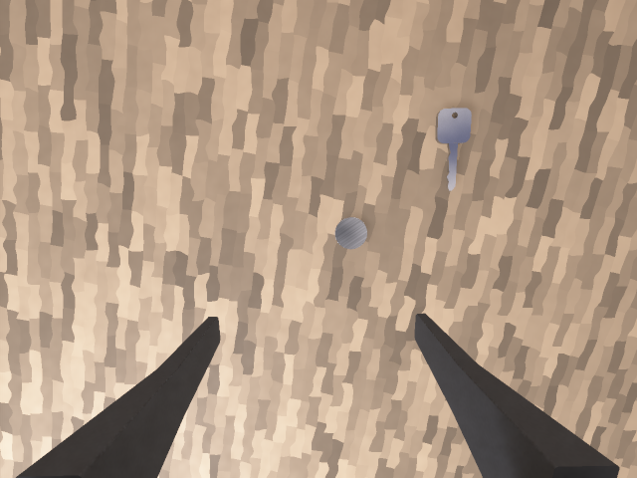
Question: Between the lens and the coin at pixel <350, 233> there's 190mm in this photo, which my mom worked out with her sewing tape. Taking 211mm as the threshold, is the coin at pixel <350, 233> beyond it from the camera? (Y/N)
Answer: N

